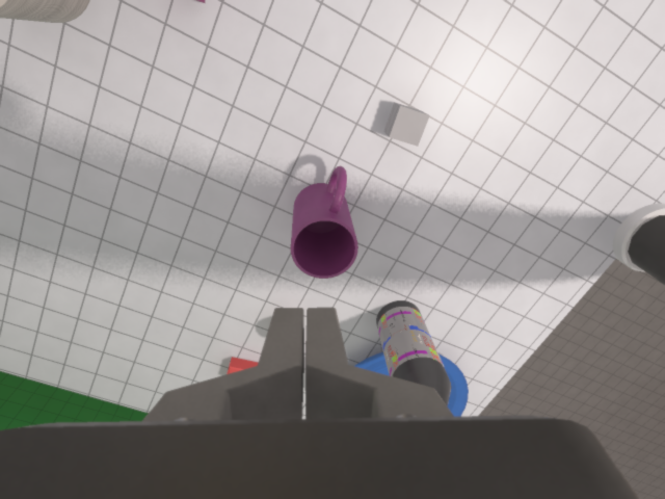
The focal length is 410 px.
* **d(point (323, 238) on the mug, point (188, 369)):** 29 centimeters
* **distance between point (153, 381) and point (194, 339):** 10.1 centimeters
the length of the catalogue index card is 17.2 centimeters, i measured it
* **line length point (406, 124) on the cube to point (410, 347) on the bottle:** 24.9 centimeters
